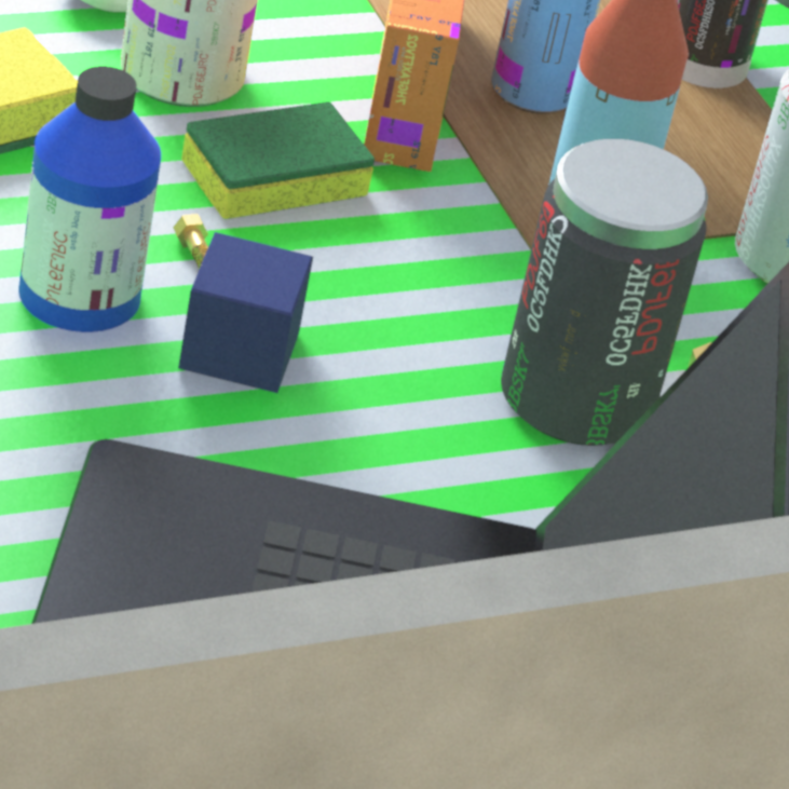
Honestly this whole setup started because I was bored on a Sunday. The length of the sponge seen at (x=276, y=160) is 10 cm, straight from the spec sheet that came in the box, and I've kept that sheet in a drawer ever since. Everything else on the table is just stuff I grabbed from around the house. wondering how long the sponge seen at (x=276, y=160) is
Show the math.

Real size ≈ 10.0 cm, as given
No estimate is needed, so the answer is 10.0 cm.
